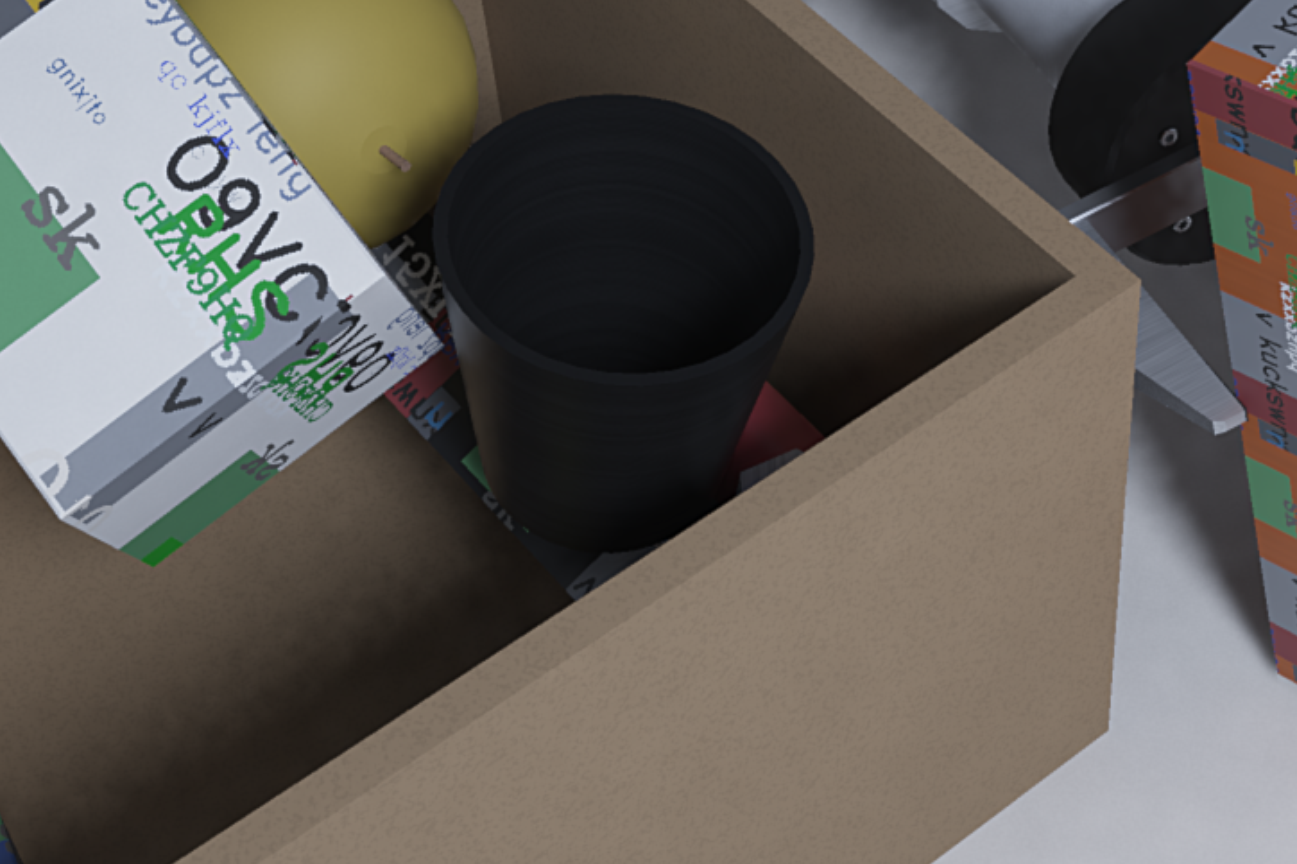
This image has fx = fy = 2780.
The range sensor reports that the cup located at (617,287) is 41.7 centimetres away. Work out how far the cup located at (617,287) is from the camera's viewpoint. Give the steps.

Depth = 41.7 cm (your figure)
No estimate is needed, so the answer is 41.7 cm.
